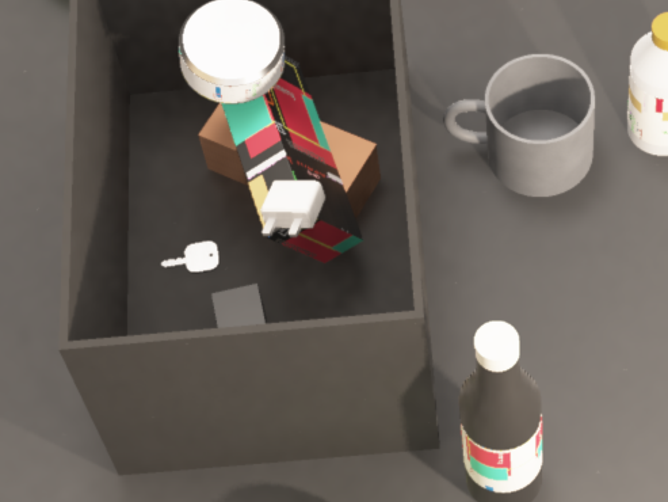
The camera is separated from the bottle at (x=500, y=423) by 1.36m.
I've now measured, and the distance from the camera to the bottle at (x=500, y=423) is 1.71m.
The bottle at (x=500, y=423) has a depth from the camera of 1.71m.
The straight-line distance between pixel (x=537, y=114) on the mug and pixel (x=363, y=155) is 0.22m.
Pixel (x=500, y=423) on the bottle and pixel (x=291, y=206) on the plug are 0.3m apart.
